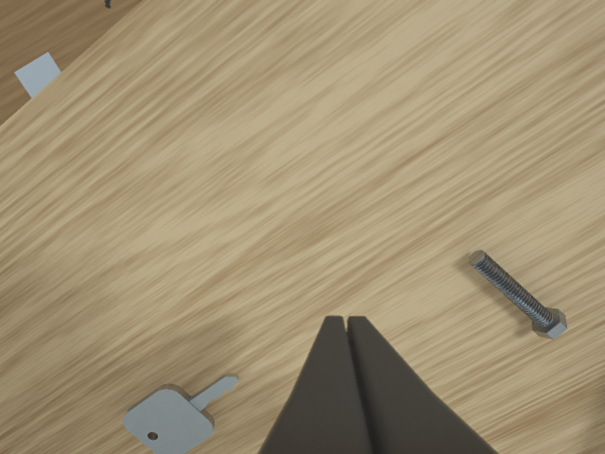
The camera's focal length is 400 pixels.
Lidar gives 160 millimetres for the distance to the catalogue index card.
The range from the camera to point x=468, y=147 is 120 millimetres.
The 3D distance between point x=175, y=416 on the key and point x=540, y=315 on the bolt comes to 133 millimetres.
